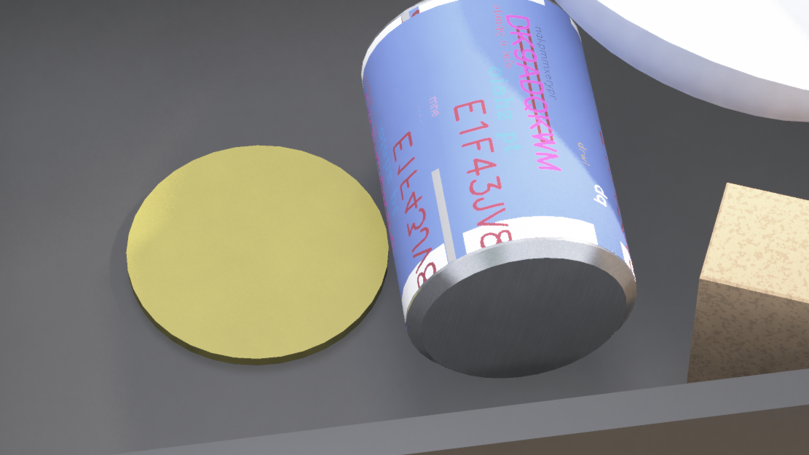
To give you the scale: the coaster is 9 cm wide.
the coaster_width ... 9 cm.
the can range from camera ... 113 cm.
